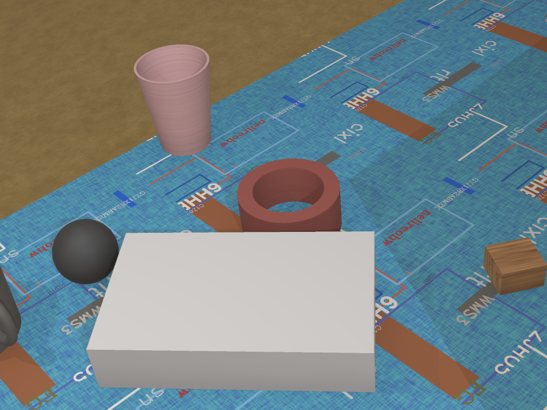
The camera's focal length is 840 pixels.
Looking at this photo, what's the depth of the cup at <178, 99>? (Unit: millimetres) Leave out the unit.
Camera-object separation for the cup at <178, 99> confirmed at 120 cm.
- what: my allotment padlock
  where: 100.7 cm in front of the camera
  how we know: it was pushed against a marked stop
1200

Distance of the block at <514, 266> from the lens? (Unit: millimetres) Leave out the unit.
986

